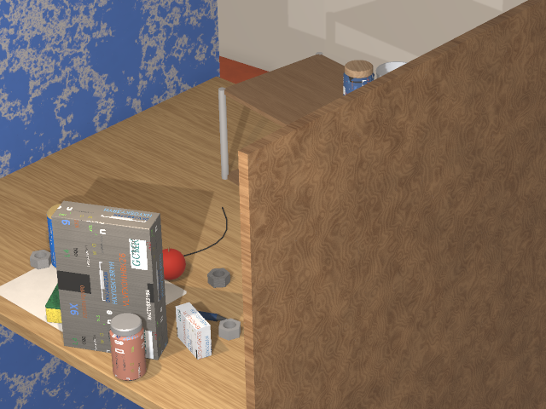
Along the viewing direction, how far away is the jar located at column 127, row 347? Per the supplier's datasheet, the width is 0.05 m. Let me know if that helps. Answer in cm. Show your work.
Physical size = 5.0 cm (from the question)
Opposite edges: (110, 348), (144, 345)
Size in pixels = sqrt((144 - 110)**2 + (348 - 345)**2) = 34 px
Focal length ~ 1660 px
Distance from the camera = focal length * physical size / size in pixels = 1660 * 5.0 / 34 = 244.1 cm
